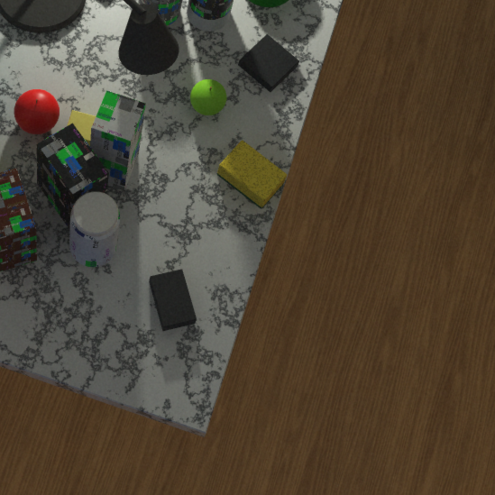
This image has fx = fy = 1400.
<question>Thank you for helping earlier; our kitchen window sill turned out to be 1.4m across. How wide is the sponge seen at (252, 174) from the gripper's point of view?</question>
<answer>0.1m</answer>
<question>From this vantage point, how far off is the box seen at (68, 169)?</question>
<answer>2.15m</answer>
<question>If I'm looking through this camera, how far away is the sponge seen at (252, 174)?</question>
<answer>2.29m</answer>
